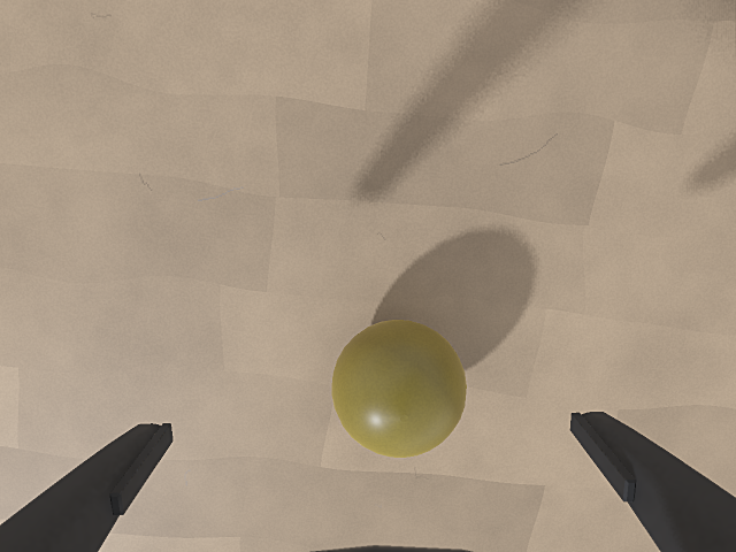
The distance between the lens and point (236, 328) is 19.4cm.
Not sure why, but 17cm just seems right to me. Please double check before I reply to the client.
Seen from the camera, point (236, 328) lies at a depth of 19.4cm.
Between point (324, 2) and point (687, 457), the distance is 22.3cm.
